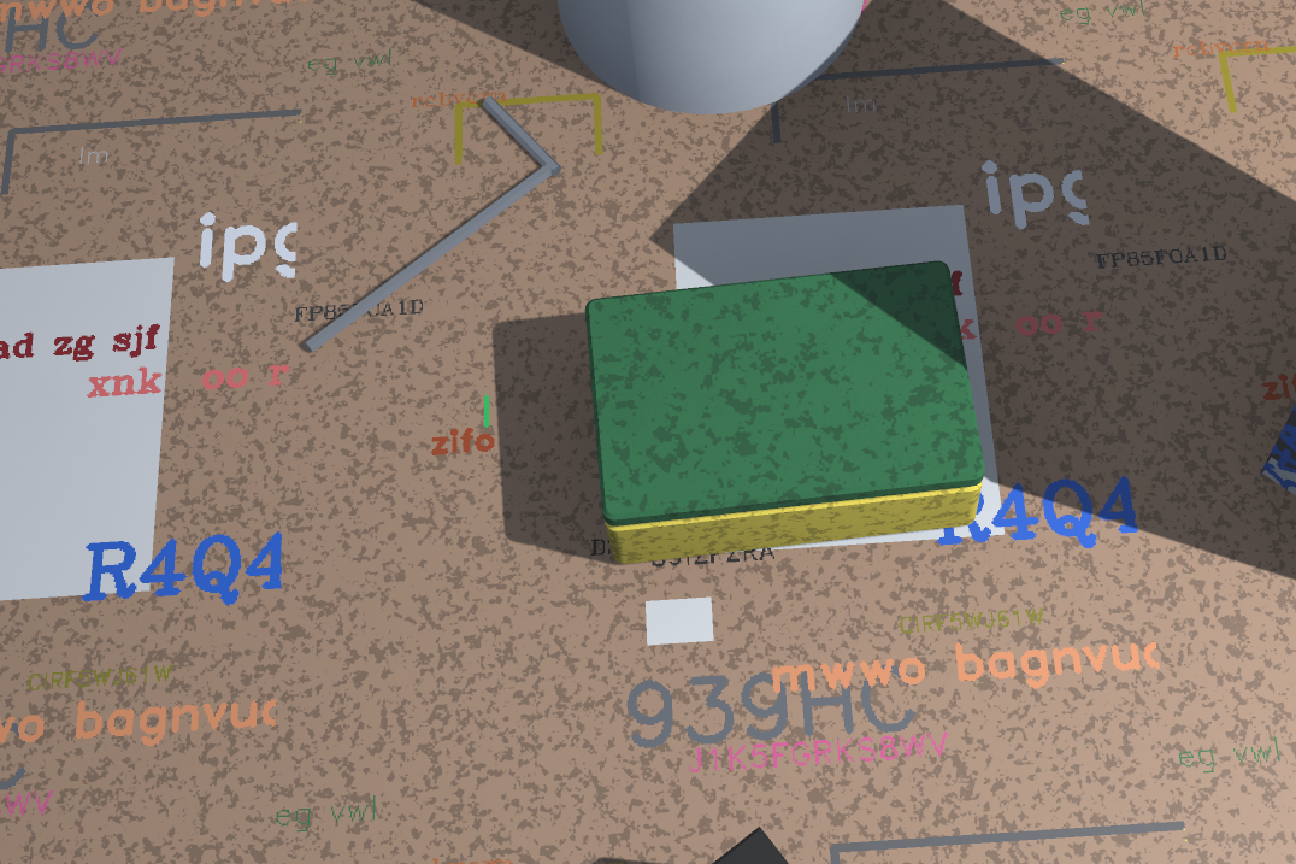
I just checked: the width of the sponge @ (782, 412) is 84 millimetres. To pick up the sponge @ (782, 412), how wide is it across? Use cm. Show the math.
Physical span = 8.4 cm (your figure)
There's nothing to calculate: the width is 8.4 cm.
